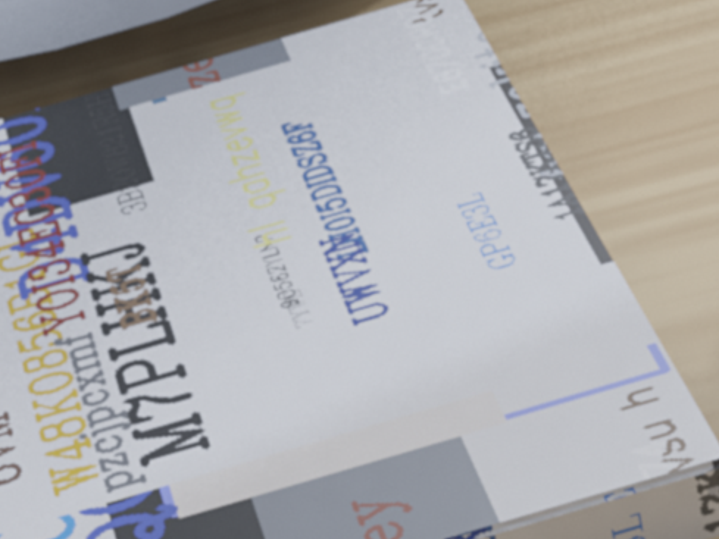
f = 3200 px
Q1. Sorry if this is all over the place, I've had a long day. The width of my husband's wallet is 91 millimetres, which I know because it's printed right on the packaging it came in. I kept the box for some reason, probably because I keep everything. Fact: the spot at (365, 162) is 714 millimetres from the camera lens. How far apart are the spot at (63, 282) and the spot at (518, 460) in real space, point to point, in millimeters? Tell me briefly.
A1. Straight line: 132 millimetres.

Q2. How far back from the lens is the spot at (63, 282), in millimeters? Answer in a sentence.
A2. That's 696 millimetres.

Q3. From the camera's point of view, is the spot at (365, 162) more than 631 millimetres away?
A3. Yes.

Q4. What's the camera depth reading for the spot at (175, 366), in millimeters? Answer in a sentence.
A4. The camera is 660 millimetres from the spot at (175, 366).

